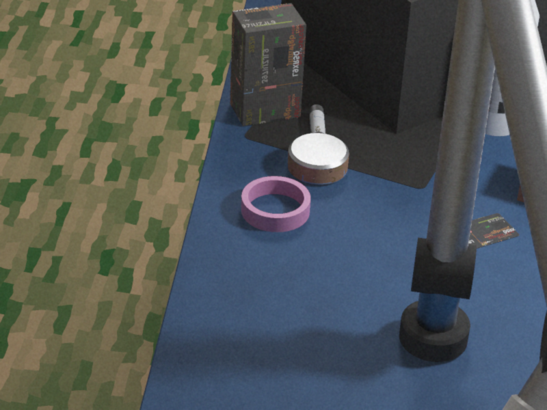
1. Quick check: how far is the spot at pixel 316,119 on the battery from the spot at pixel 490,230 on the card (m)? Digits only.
0.32
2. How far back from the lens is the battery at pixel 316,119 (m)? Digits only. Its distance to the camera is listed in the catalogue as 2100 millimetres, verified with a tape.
2.1
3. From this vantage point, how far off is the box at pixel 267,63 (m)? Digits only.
2.06
